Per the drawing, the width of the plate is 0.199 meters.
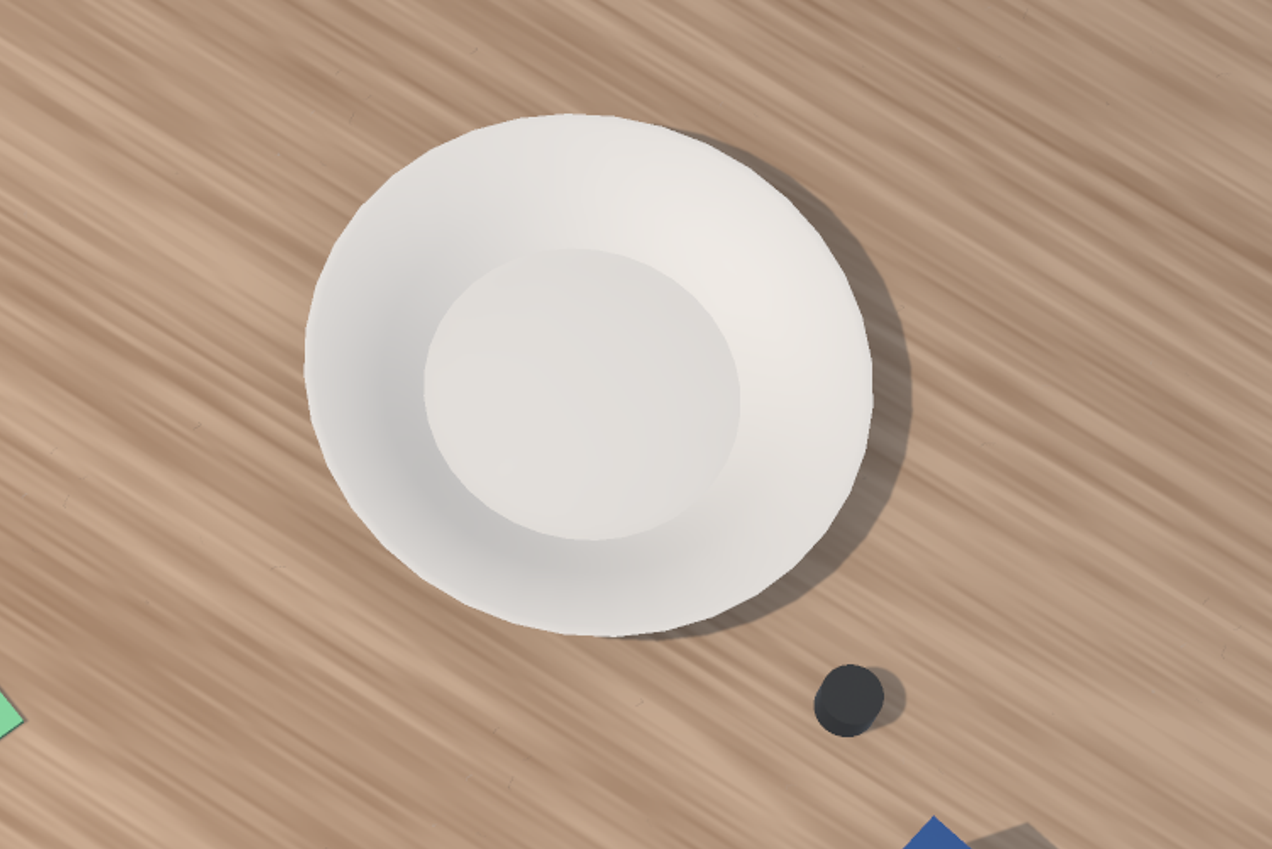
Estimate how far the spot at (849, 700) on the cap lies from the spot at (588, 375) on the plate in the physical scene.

0.151 meters.

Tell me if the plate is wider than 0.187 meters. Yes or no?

Yes.

